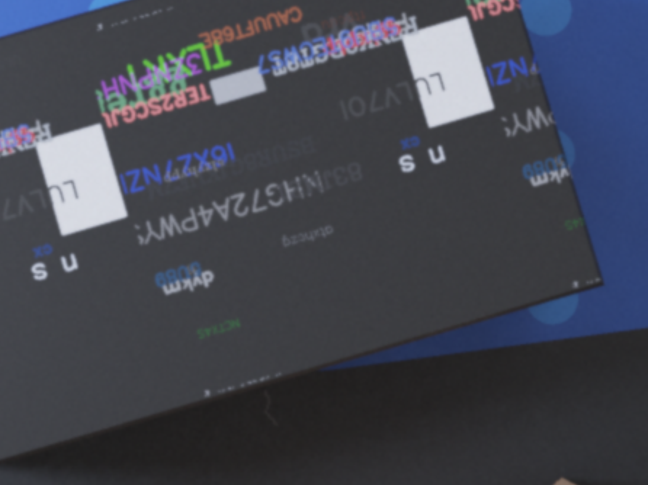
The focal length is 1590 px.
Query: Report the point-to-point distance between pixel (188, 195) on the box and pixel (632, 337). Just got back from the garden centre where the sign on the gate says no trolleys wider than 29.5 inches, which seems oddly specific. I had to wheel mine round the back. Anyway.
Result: 4.6 inches
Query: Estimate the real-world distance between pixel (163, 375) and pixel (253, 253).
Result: 1 inch
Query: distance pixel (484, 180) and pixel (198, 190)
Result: 2 inches
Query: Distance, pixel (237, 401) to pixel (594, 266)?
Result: 3.8 inches
